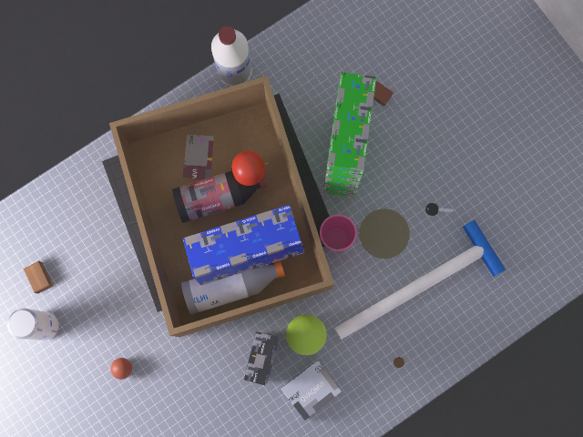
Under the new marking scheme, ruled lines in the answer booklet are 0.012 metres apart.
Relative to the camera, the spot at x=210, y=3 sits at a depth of 2.64 metres.
